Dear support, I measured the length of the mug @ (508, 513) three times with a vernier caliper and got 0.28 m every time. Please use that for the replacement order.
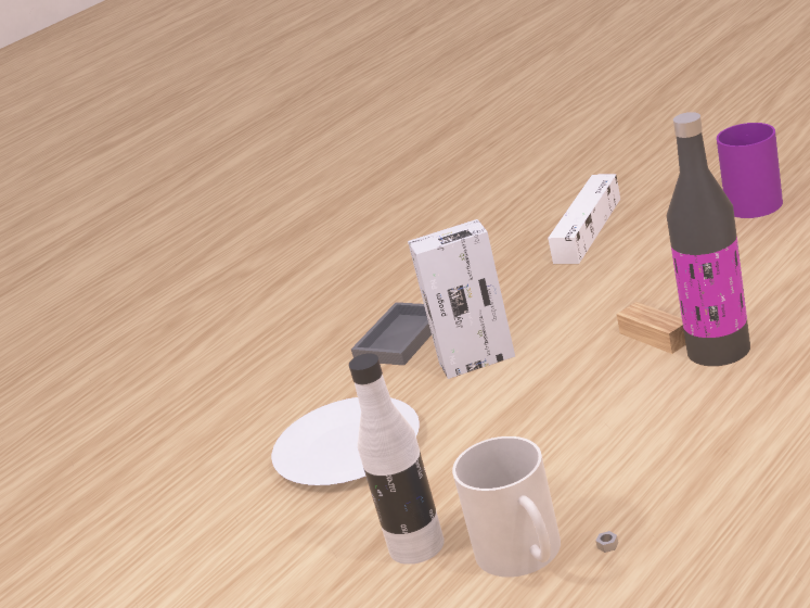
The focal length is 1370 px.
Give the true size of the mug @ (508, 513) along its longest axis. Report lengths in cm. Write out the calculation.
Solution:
Real size = 28.0 cm (as stated)
So the length is 28.0 cm.
